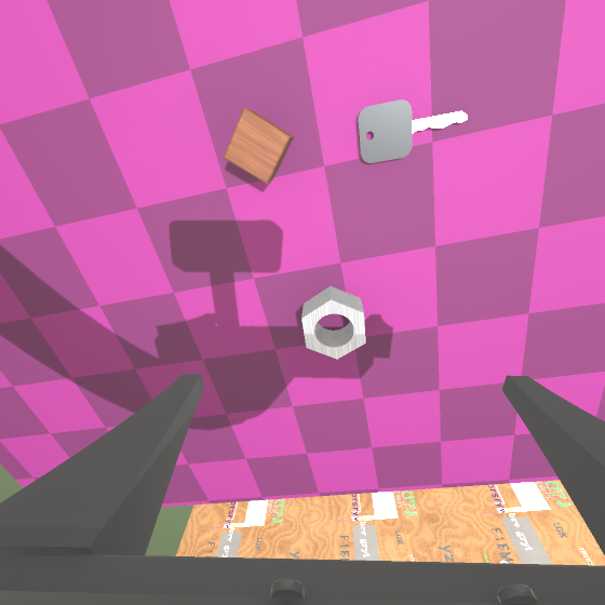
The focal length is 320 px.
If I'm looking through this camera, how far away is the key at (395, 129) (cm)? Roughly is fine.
16 centimeters
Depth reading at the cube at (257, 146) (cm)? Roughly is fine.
15 centimeters
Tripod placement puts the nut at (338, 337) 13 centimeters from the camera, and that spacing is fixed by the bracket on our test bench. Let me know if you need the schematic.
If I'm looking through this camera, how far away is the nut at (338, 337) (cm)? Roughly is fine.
13 centimeters
